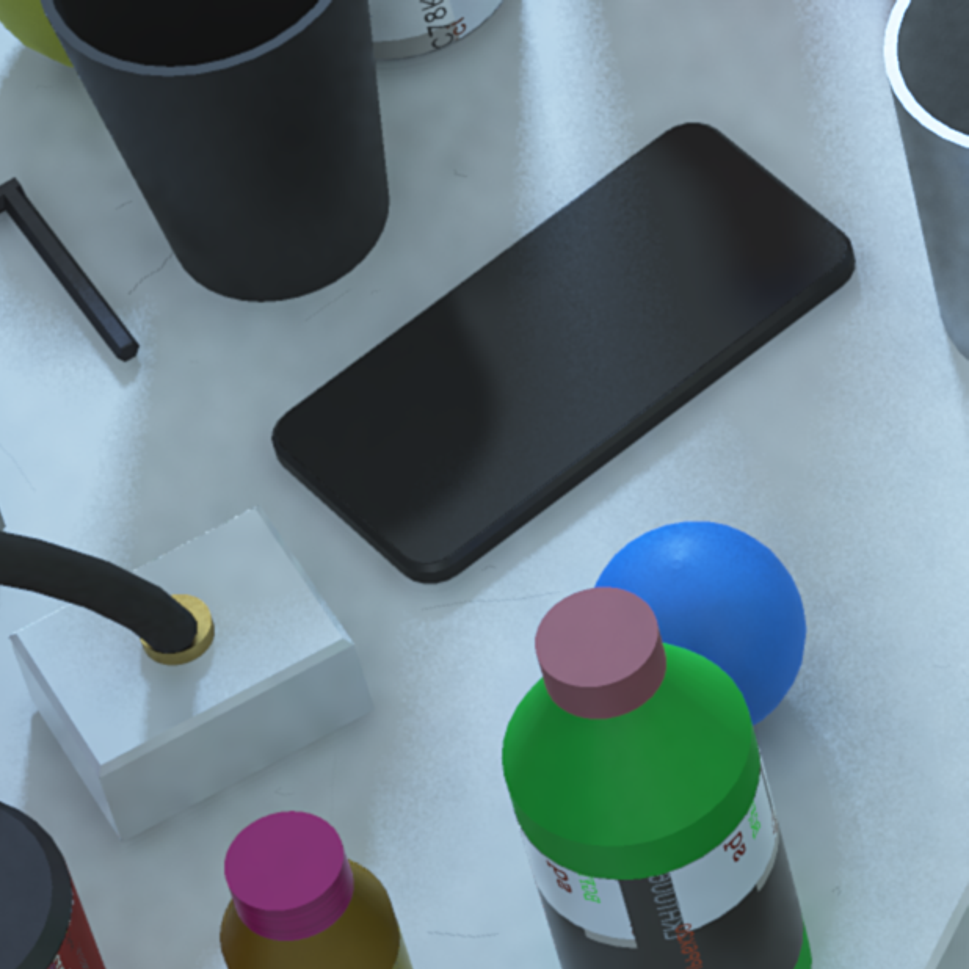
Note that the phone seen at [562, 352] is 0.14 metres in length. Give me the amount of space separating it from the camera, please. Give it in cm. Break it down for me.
Real span ~ 14.0 cm (your figure)
Opposite edges: (340, 517), (784, 184)
Span in pixels = sqrt((784 - 340)**2 + (517 - 184)**2) = 555 px
Focal length ~ 8480 px
Depth = focal length * real span / span in pixels = 8480 * 14.0 / 555 = 213.9 cm
